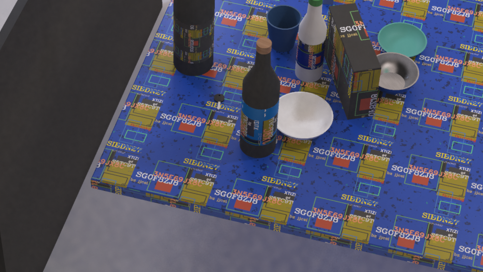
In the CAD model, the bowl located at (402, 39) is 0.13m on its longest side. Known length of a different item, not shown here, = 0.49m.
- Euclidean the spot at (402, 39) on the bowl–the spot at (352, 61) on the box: 0.35m
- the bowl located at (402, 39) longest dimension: 0.13m
